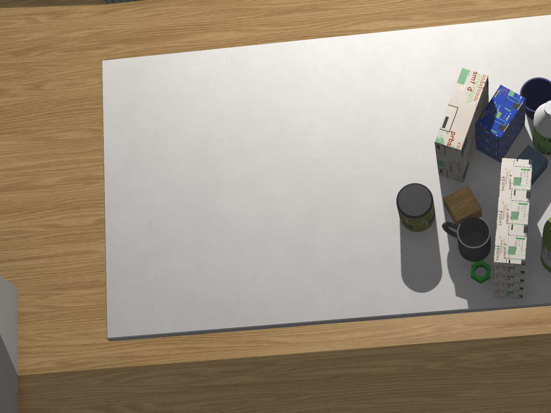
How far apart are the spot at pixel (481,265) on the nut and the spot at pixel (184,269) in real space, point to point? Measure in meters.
0.6 metres
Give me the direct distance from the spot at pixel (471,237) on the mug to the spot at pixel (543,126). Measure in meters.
0.3 metres
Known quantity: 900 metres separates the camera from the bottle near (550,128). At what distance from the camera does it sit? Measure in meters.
It looks closer to 3 metres, so I'd double-check that 900 metres.
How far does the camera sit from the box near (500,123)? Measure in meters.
3 metres
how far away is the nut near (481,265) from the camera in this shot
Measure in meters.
3 metres
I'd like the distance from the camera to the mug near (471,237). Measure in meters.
3.1 metres
